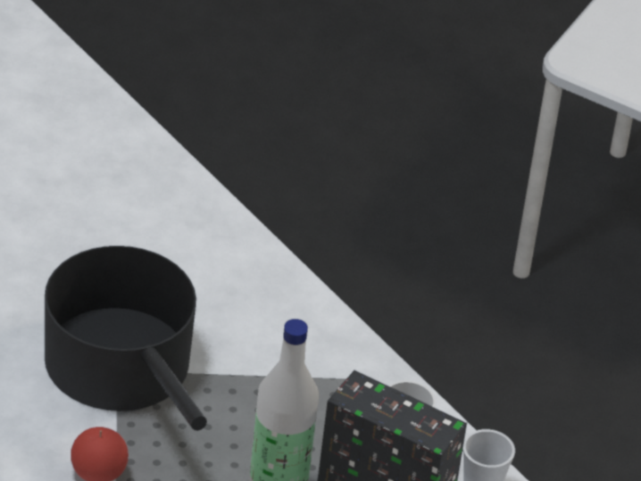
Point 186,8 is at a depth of 6.1 metres.
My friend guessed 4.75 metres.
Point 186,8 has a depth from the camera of 6.1 metres.
